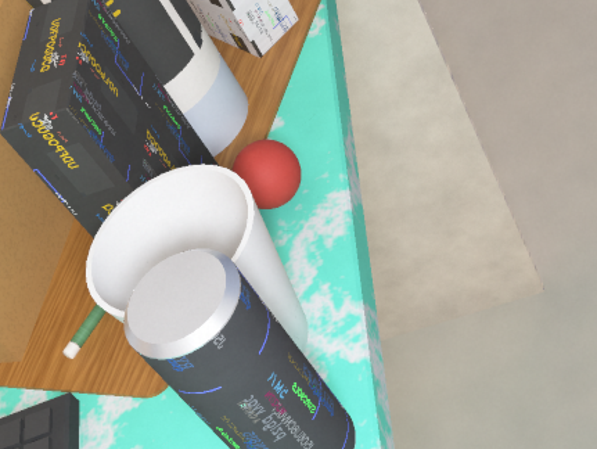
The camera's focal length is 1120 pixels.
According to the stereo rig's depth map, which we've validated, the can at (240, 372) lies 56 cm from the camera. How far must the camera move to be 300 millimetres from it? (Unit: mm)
That would be 260 millimetres.
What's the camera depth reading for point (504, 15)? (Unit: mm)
The camera is 2465 millimetres from point (504, 15).
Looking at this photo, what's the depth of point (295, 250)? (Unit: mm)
That's 783 millimetres.
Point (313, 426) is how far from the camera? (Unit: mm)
Depth: 615 millimetres.
